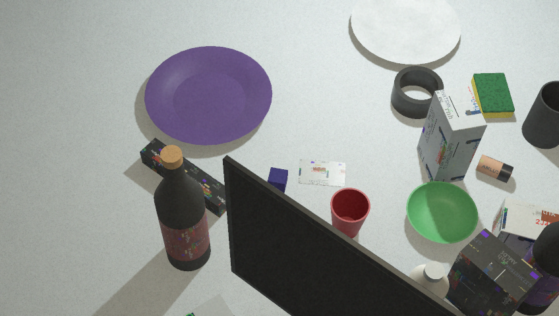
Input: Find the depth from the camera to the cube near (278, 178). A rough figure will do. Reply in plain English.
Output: Somewhere near 51 inches.
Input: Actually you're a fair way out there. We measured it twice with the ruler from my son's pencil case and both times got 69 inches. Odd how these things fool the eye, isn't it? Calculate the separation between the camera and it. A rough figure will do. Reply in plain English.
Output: It's 69 inches away.
